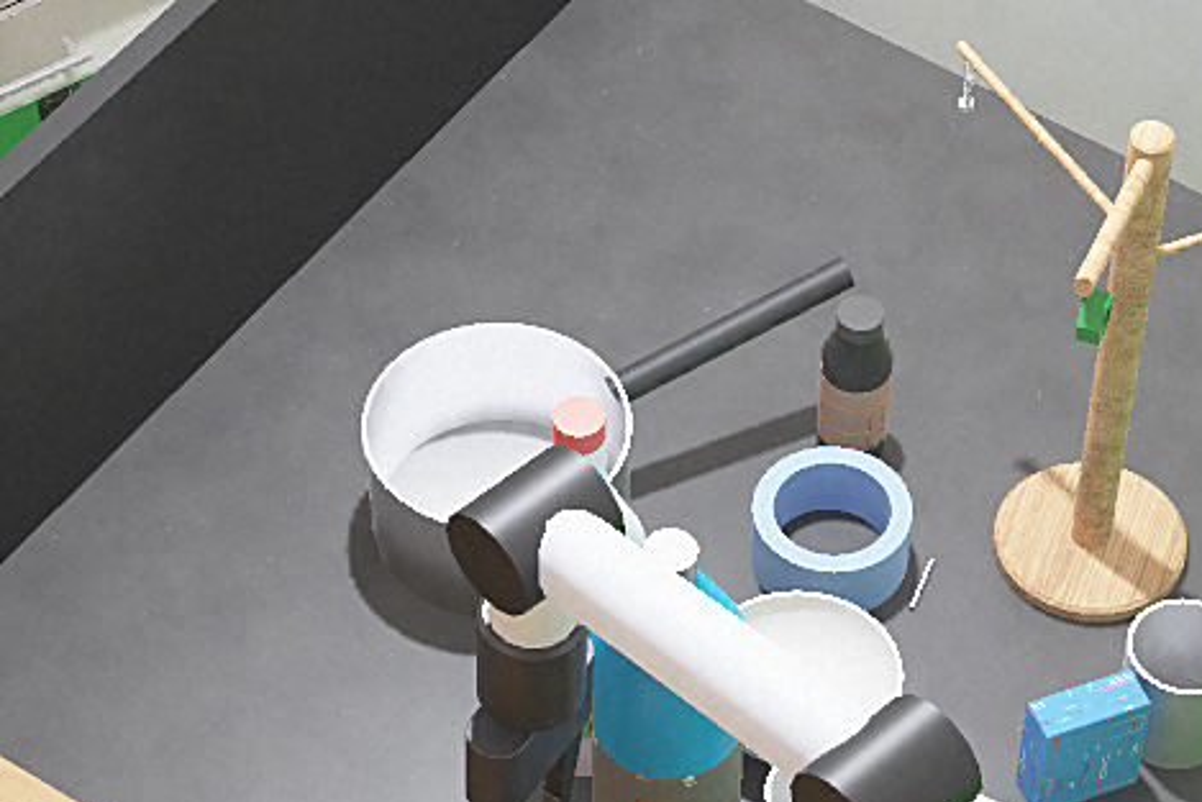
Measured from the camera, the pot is 8.4 feet away.
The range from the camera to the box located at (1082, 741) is 7.7 feet.
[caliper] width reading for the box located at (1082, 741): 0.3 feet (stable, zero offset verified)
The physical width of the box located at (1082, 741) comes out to 0.3 feet.
